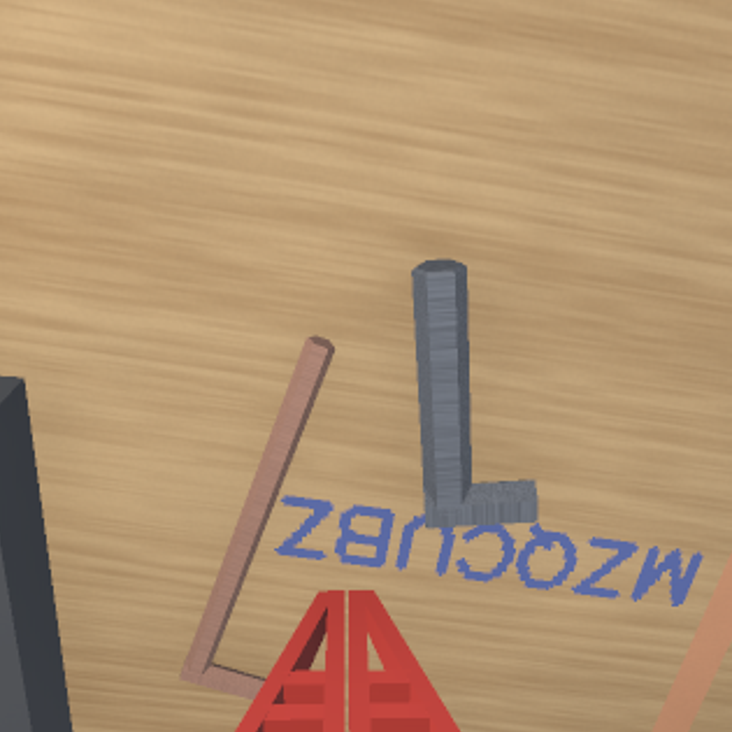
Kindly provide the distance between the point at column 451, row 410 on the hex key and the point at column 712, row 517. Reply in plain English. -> Estimated: 5.7 cm.
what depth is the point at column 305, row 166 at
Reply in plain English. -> It's about 13.3 cm away.
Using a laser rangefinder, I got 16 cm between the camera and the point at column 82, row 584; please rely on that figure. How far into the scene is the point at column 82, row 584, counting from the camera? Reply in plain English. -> From what you told me, 16 cm.
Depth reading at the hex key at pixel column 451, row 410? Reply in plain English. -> It's 13.6 cm away.
